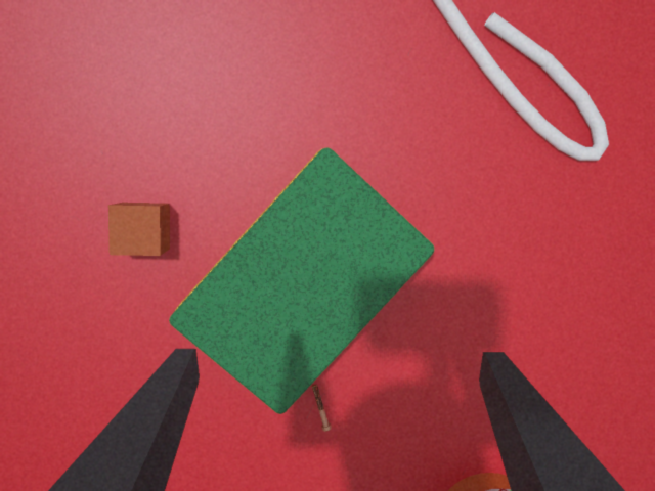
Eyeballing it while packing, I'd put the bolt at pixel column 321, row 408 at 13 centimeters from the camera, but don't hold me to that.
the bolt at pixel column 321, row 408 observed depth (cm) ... 27.8
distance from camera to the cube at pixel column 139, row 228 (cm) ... 24.2
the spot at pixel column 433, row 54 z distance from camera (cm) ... 26.3
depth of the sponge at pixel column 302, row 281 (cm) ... 24.2
